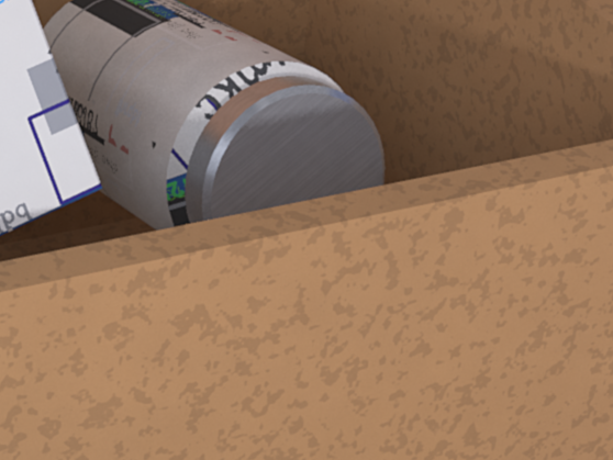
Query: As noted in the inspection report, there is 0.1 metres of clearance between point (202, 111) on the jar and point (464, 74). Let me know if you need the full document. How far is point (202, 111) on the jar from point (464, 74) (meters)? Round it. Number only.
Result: 0.1
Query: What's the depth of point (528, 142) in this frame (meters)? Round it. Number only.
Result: 0.58
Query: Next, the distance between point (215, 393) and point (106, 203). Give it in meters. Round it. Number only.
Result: 0.22
